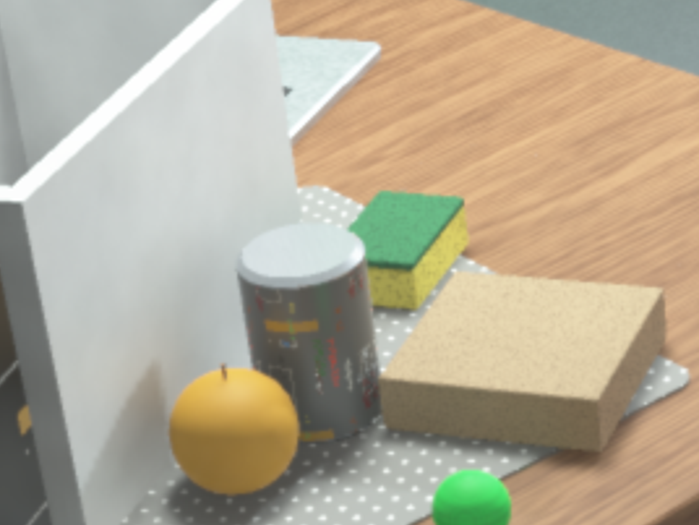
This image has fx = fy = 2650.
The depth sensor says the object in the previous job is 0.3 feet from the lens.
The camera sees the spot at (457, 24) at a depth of 6.8 feet.
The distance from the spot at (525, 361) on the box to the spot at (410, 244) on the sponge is 0.6 feet.
